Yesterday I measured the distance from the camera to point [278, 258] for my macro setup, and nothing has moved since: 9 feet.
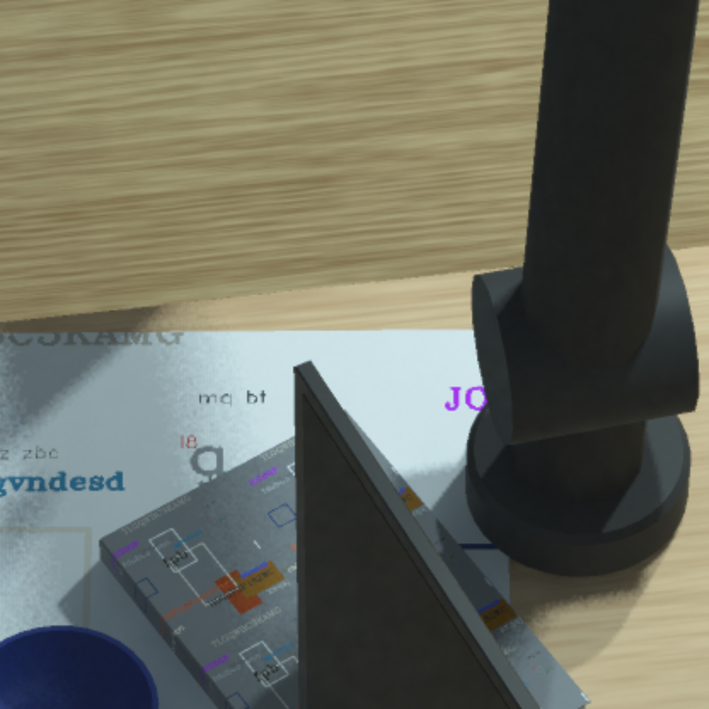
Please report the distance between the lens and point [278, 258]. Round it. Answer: 9 feet, as you mentioned.
